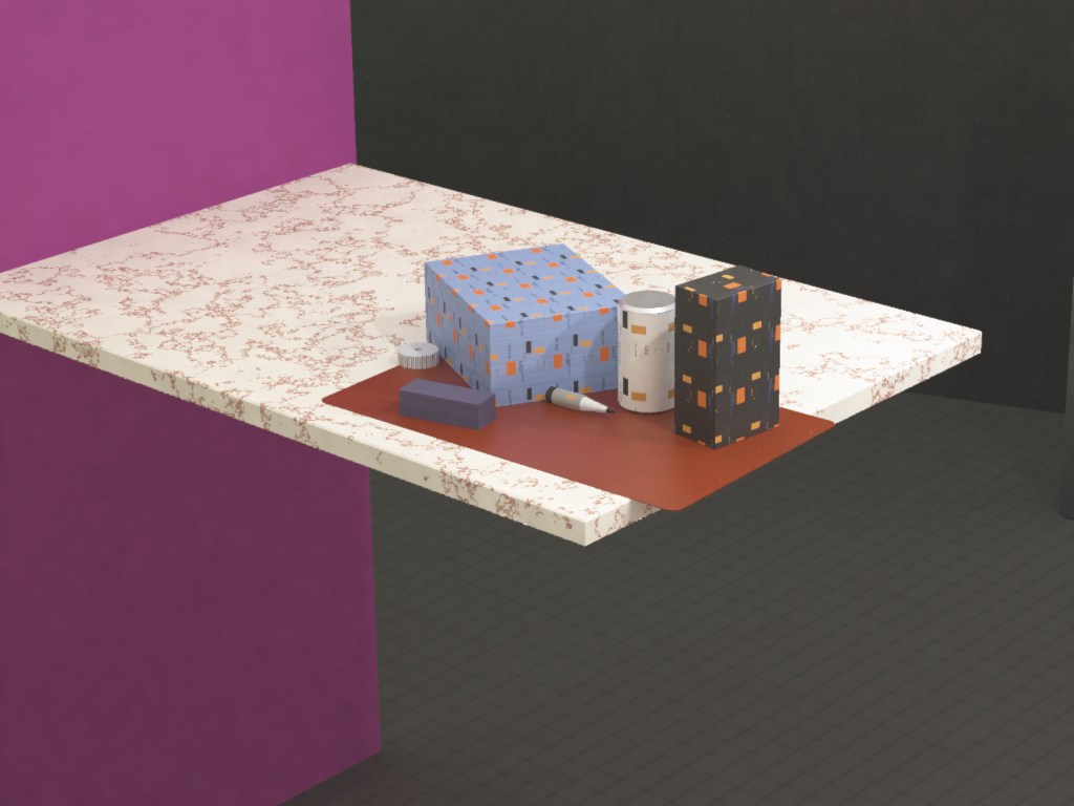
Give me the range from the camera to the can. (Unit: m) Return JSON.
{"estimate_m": 2.88}
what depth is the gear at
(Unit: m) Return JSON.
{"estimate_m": 3.05}
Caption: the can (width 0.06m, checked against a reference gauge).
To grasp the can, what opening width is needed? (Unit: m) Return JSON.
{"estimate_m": 0.06}
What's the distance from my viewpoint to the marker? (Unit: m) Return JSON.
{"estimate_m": 2.93}
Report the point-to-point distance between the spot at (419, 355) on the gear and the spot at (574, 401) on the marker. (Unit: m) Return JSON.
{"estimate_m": 0.22}
